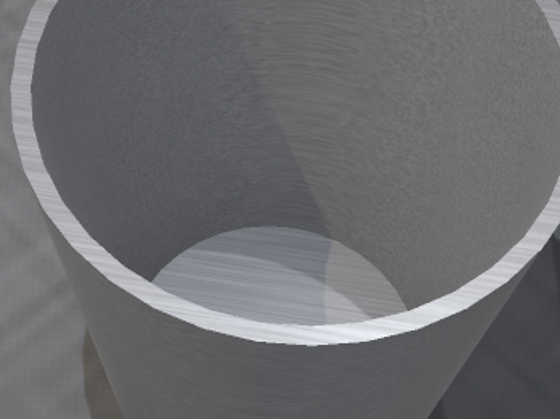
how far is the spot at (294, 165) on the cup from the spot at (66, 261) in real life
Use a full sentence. The 3D distance between the spot at (294, 165) on the cup and the spot at (66, 261) comes to 0.084 m.
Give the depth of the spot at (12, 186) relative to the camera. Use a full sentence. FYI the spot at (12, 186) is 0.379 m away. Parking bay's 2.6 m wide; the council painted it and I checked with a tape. Measured from the camera, the spot at (12, 186) is 0.379 m away.
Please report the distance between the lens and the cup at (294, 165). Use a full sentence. Relative to the camera, the cup at (294, 165) sits at a depth of 0.358 m.
